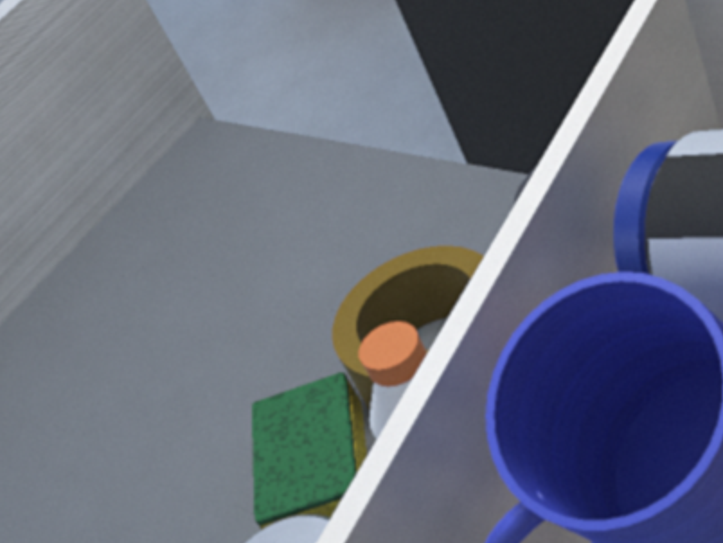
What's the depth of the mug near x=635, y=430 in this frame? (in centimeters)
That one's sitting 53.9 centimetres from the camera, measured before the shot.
53.9 centimetres
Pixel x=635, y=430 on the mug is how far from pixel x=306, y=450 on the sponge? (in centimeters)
30.8 centimetres
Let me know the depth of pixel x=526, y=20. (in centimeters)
127.5 centimetres
